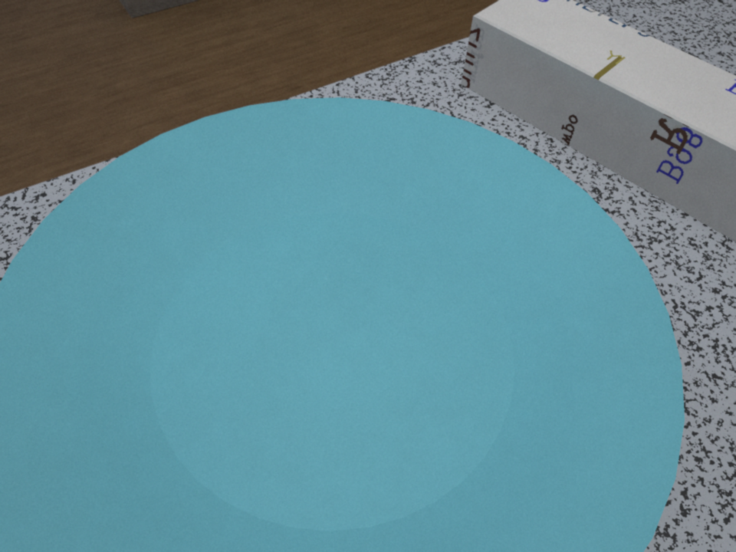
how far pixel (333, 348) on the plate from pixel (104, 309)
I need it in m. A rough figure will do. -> 0.07 m.
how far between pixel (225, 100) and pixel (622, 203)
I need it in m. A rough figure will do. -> 1.27 m.
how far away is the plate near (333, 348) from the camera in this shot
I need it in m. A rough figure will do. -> 0.2 m.
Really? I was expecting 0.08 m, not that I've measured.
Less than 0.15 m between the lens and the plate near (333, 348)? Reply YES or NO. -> NO.
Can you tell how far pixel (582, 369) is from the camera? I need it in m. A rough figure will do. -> 0.19 m.
